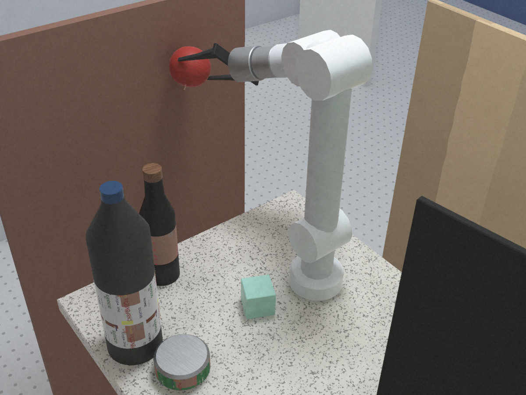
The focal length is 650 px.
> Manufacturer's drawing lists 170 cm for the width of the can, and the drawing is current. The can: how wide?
It looks closer to 8.3 cm, so I'd double-check that 170 cm.
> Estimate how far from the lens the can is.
97.5 cm
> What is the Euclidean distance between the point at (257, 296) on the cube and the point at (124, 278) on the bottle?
25.1 cm
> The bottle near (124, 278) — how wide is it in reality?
8.5 cm
